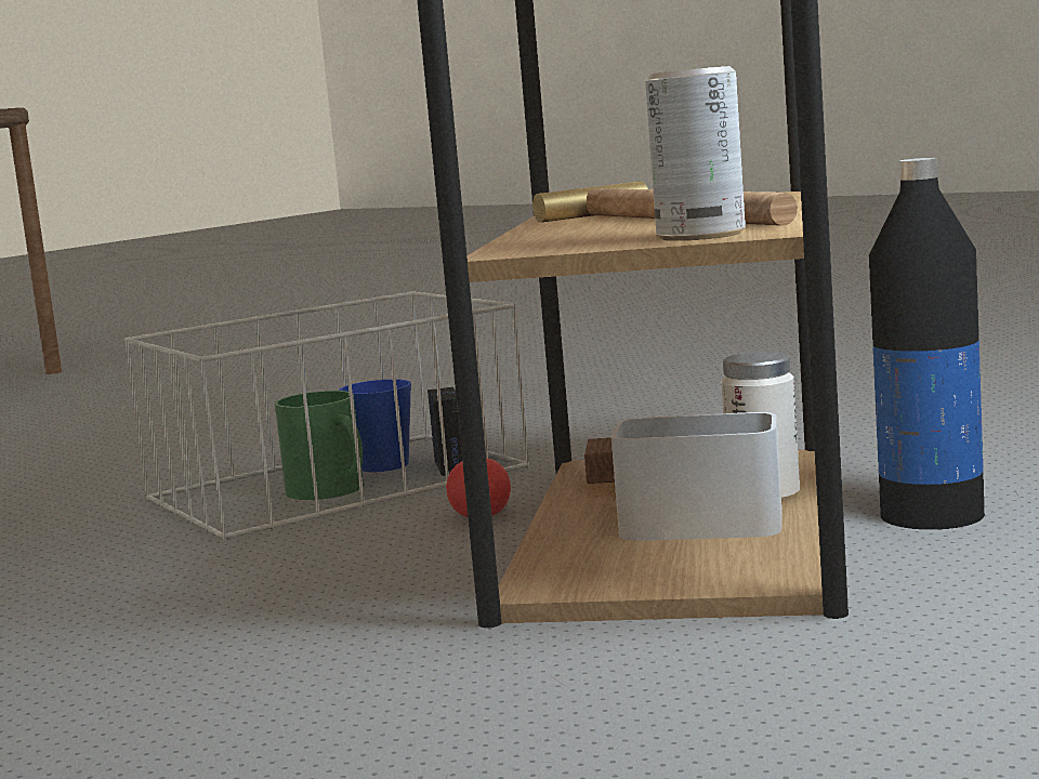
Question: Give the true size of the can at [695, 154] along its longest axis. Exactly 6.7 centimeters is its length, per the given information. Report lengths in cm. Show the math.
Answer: True size ≈ 6.7 cm (from the question)
No estimate is needed, so the answer is 6.7 cm.
